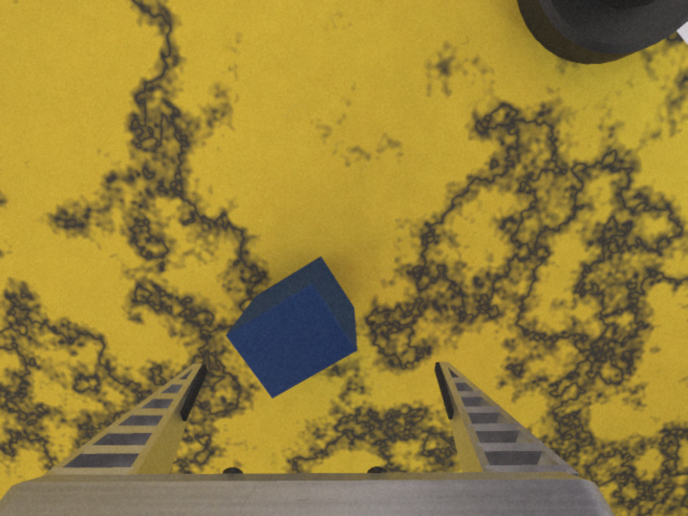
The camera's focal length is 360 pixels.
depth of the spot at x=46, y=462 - 25cm.
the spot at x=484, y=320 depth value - 22cm.
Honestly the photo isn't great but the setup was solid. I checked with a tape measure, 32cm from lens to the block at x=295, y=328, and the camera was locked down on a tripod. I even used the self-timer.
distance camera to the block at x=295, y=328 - 32cm.
